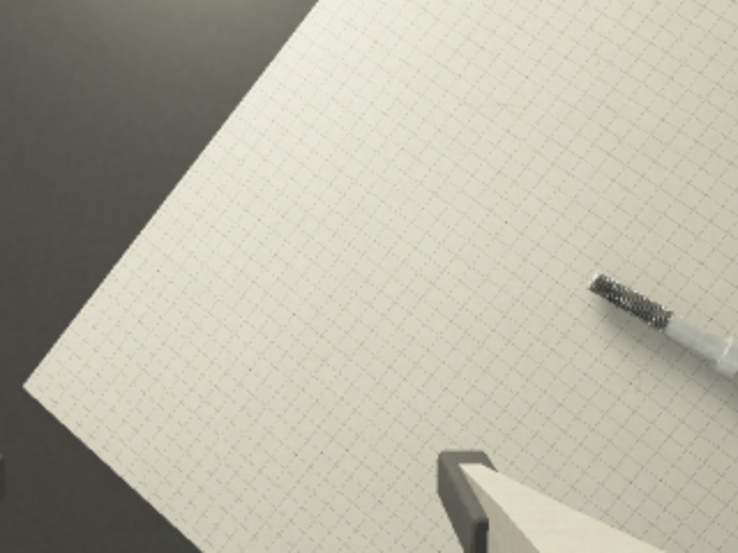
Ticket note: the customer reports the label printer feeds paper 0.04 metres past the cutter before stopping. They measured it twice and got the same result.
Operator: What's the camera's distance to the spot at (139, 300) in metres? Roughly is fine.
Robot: About 0.4 metres
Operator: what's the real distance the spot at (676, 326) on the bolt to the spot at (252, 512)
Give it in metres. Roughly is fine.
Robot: About 0.19 metres
